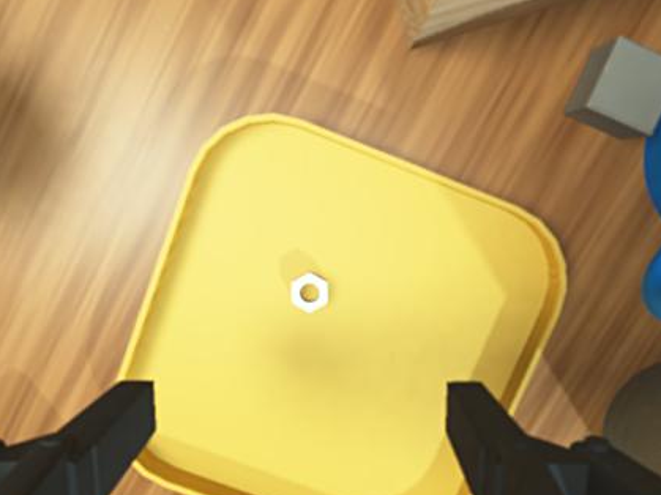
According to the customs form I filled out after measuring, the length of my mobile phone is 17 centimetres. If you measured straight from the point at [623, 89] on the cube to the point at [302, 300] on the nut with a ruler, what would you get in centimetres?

13

